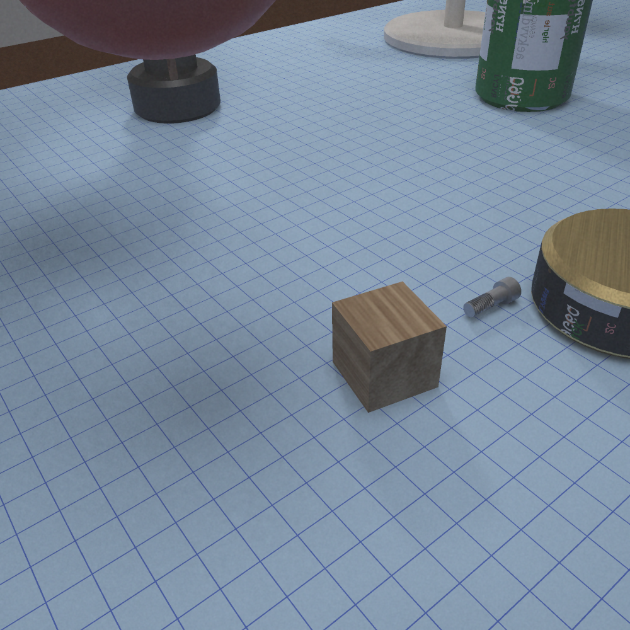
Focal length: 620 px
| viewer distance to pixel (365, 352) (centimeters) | 24 |
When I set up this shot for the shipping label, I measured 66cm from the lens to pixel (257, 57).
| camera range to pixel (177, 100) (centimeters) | 50 |
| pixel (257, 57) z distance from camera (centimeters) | 66 |
